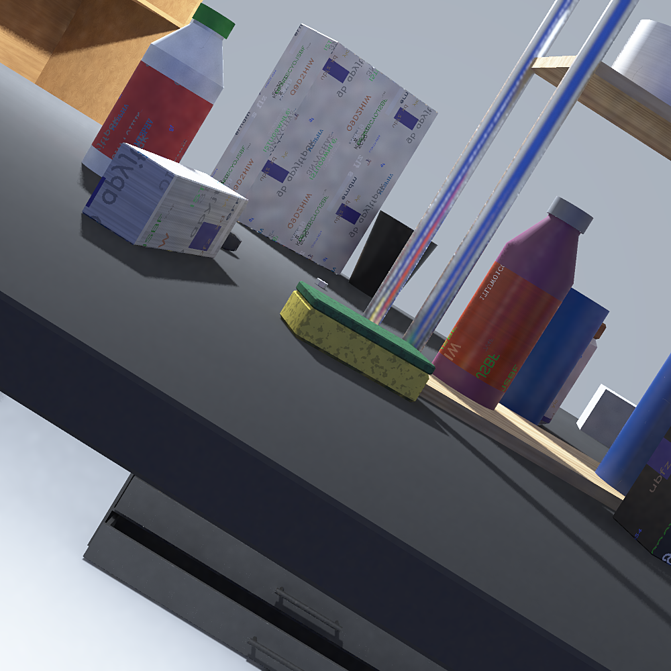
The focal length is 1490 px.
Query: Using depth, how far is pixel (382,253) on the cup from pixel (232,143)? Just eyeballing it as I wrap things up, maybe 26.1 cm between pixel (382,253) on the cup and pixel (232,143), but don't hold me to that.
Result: 19.1 cm.
